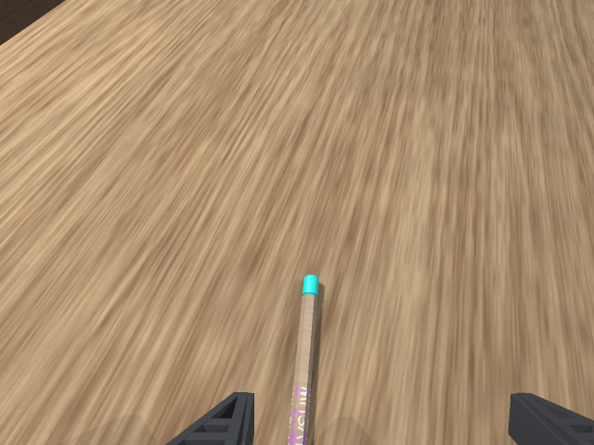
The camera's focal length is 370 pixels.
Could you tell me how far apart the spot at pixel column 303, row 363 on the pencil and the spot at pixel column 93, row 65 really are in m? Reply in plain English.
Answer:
The direct distance between the spot at pixel column 303, row 363 on the pencil and the spot at pixel column 93, row 65 works out to 0.248m.
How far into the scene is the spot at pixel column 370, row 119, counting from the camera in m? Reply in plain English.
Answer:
The z-distance from the camera to the spot at pixel column 370, row 119 is 0.251m.
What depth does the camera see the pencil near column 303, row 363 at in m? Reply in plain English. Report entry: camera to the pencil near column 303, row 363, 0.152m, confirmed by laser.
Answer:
The camera sees the pencil near column 303, row 363 at a depth of 0.152m.
